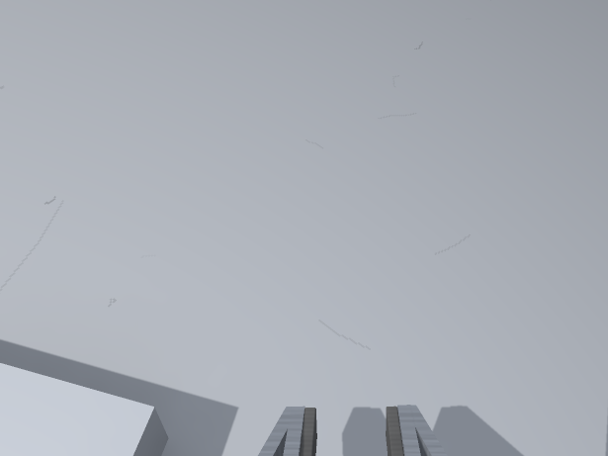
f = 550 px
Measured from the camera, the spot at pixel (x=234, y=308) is 16.5 centimetres away.
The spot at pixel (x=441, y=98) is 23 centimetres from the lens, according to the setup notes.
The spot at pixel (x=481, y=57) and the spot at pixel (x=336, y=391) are 17.1 centimetres apart.
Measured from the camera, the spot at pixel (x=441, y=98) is 23 centimetres away.
